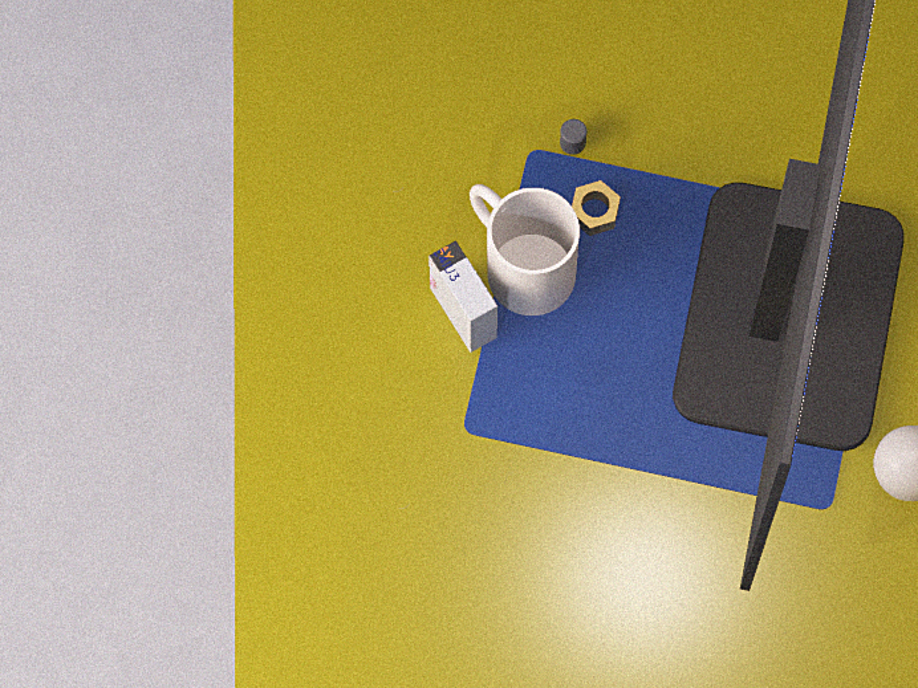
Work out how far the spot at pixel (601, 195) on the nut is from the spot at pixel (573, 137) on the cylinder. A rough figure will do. about 6 centimeters
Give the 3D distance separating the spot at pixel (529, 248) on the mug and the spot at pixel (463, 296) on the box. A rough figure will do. about 12 centimeters
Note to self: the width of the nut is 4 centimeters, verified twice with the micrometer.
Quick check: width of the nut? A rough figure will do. 4 centimeters
